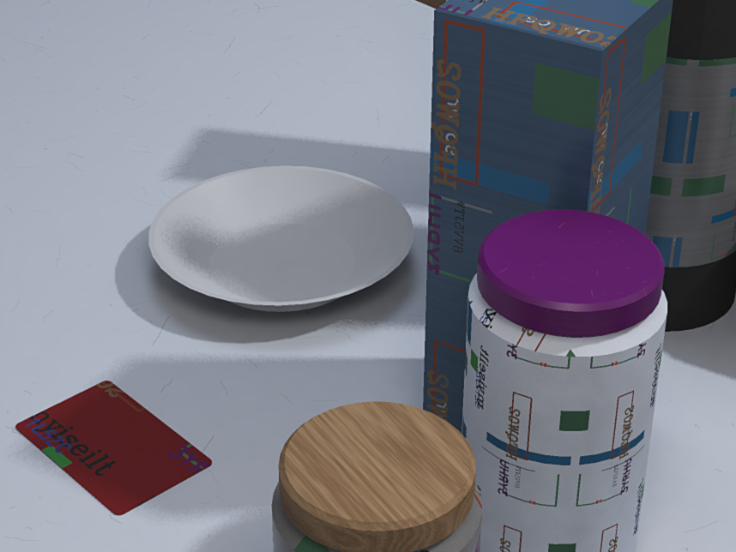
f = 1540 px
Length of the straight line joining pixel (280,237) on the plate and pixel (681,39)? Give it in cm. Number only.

26.5

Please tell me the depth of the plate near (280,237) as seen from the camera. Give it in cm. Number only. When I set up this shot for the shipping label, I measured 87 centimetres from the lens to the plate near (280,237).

87

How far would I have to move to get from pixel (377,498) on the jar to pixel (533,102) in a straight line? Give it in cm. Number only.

18.2

